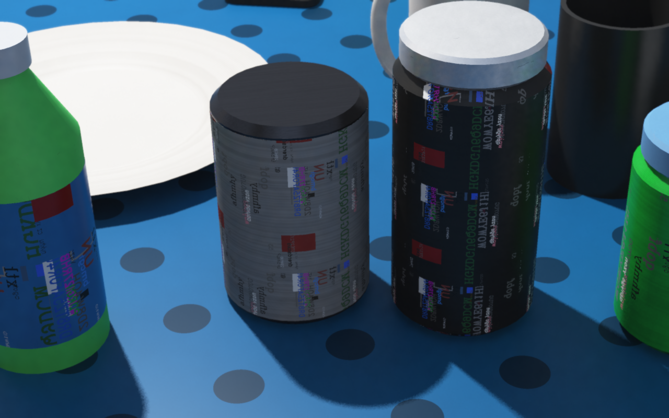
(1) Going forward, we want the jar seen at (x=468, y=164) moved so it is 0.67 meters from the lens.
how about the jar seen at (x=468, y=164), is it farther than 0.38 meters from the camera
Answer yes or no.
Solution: yes
